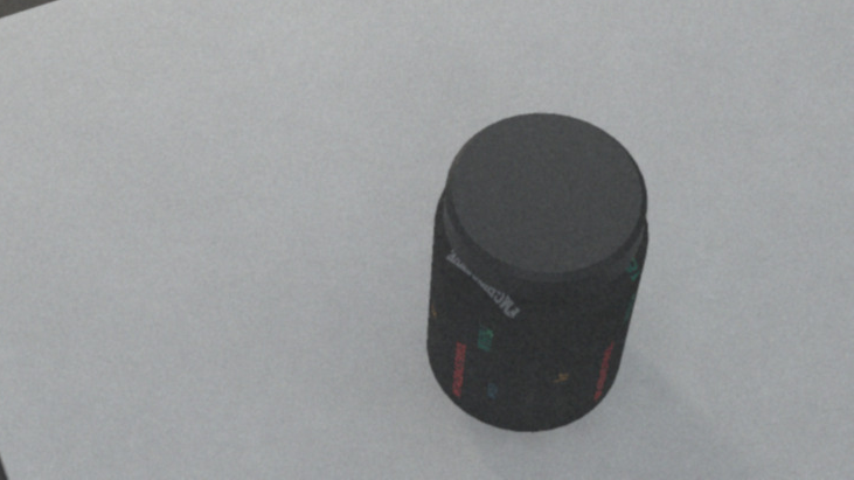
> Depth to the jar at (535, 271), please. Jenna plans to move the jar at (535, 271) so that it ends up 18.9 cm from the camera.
54.9 cm
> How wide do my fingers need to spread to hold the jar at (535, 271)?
6.2 cm
